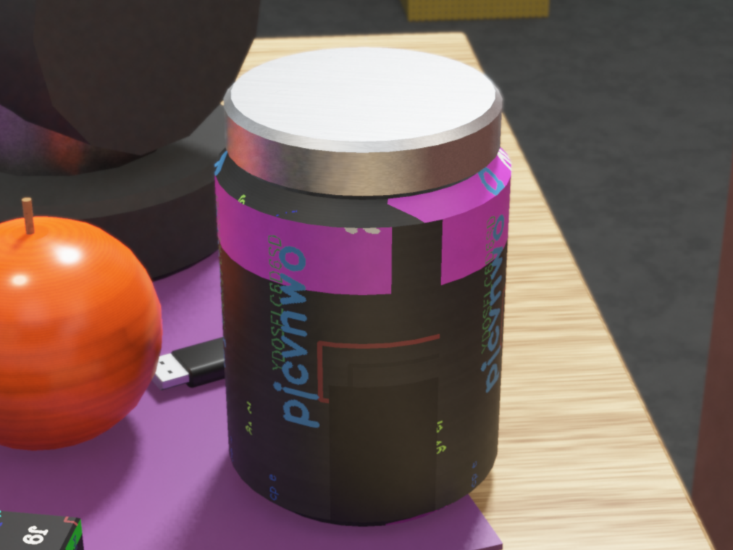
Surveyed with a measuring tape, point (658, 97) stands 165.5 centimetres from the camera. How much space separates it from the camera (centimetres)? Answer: 165.5
